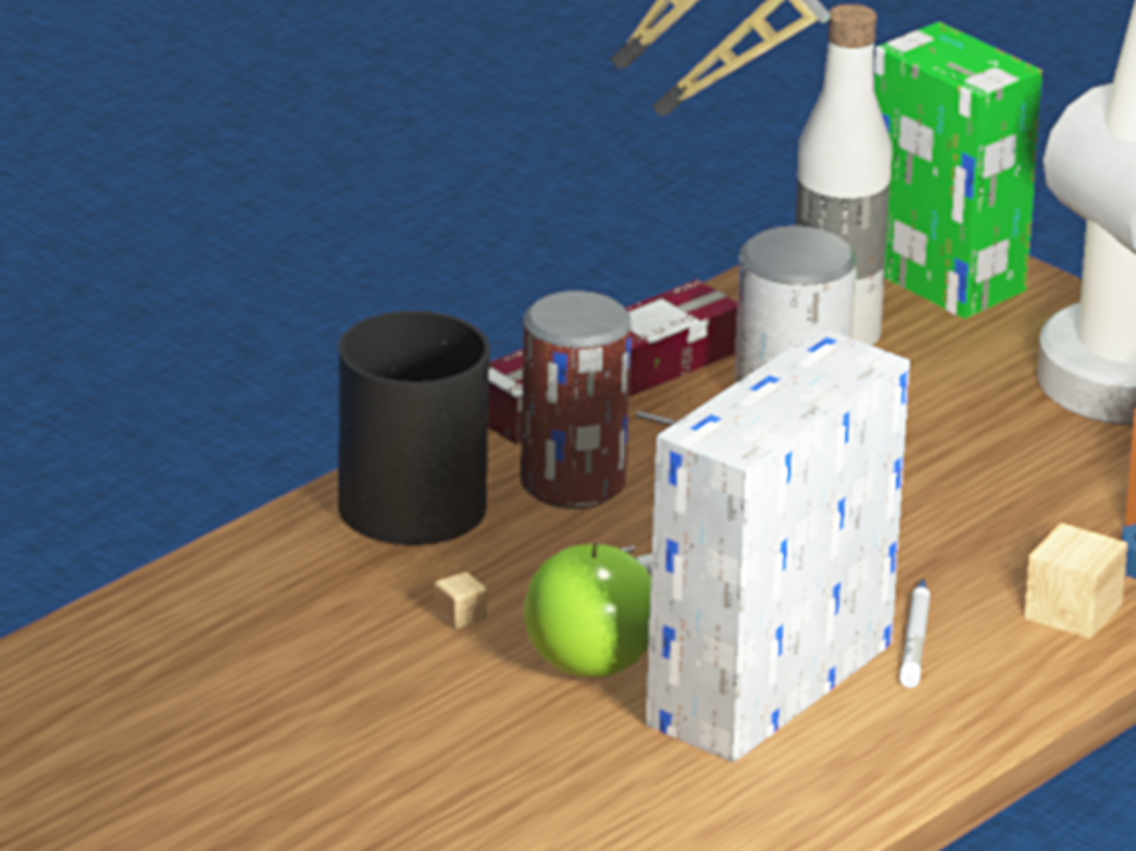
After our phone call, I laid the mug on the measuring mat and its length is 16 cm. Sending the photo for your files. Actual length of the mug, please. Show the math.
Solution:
Physical size = 16.0 cm, as given
No estimate is needed, so the answer is 16.0 cm.
